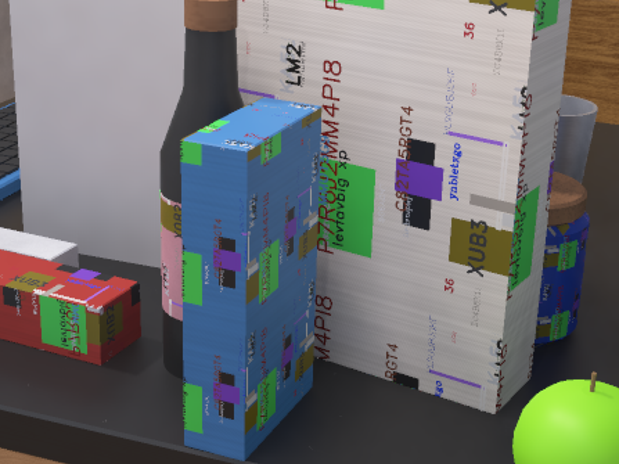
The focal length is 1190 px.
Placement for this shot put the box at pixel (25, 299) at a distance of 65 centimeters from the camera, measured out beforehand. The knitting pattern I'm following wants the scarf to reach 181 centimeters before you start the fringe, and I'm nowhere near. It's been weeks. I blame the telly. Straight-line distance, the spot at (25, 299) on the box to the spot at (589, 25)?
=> 229 centimeters
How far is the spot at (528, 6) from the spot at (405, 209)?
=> 12 centimeters
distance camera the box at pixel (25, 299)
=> 65 centimeters
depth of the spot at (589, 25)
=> 273 centimeters
